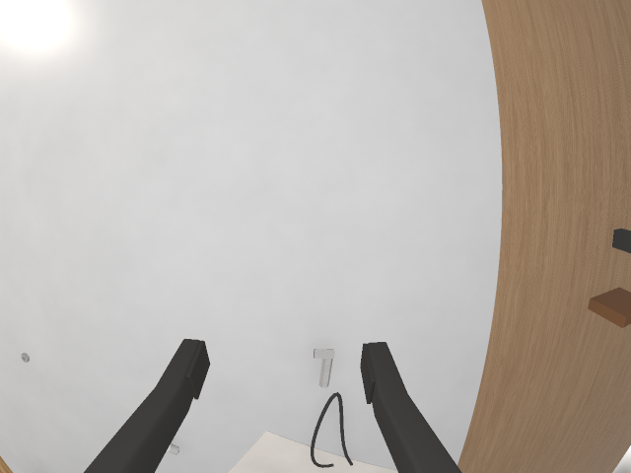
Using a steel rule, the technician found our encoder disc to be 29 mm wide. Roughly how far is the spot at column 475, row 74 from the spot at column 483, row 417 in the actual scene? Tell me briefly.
Straight line: 1931 mm.
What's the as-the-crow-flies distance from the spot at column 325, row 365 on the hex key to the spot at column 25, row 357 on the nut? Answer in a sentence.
That's roughly 323 mm.
